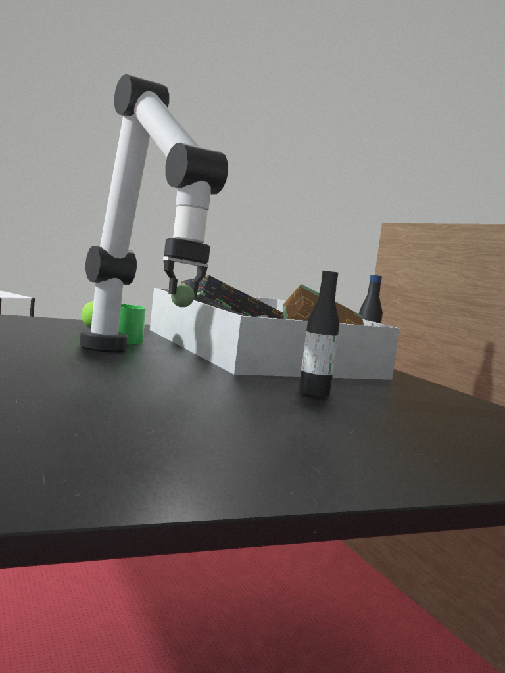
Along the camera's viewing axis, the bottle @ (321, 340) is 121 cm out.
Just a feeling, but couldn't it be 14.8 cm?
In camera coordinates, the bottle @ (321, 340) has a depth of 121 cm.
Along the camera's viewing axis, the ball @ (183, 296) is 117.5 cm out.
